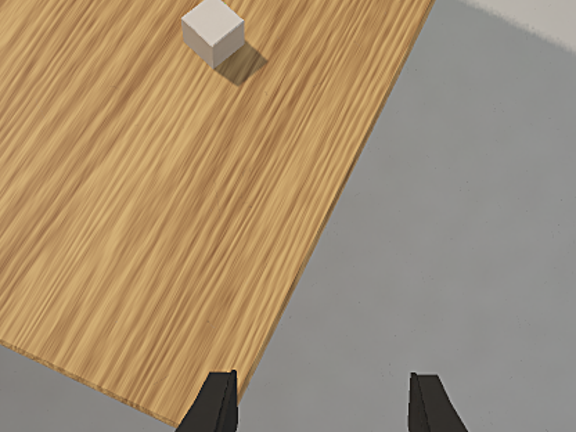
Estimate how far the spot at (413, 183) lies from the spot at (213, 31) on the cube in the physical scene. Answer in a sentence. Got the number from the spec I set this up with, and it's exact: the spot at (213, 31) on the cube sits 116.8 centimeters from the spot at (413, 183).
It comes to 116.8 centimeters.
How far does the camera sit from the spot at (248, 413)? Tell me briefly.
150 centimeters.
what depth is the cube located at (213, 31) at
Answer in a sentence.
The depth is 57.5 centimeters.
